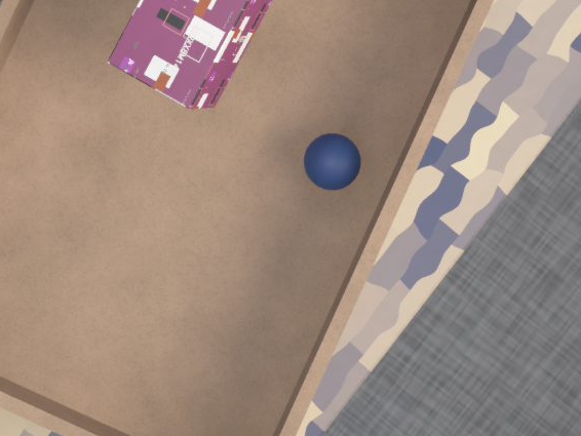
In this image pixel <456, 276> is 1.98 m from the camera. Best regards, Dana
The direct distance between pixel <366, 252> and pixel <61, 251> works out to 0.18 m.
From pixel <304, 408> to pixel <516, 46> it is 0.24 m.
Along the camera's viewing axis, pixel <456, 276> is 1.98 m out.
